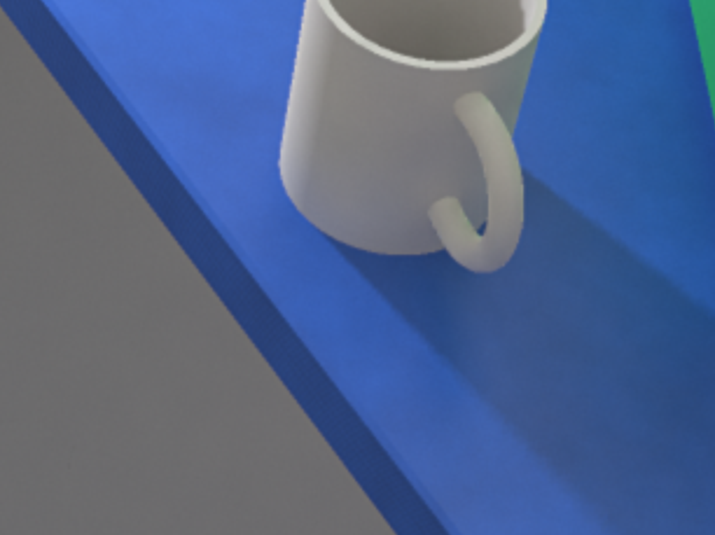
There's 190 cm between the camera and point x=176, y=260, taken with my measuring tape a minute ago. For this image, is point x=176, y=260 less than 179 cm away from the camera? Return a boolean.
False
